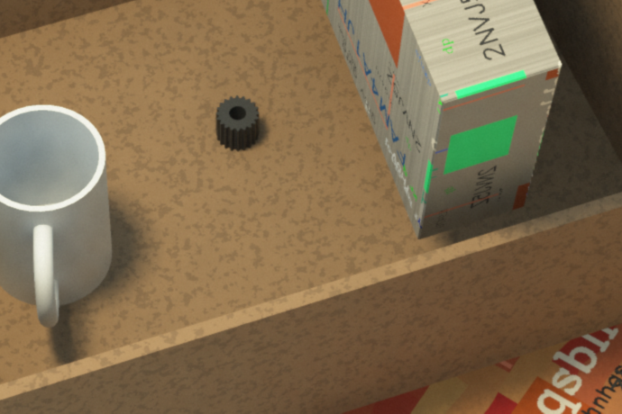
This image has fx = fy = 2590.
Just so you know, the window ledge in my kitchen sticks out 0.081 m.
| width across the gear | 0.023 m |
